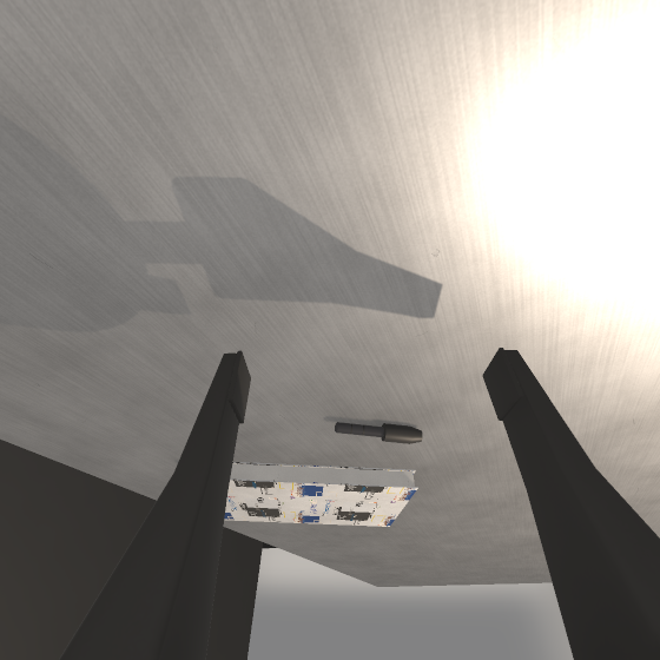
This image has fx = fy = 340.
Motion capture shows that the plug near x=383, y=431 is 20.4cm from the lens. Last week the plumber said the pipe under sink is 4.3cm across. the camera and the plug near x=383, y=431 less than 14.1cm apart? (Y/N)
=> N
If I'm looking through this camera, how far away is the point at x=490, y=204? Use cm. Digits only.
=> 10.5
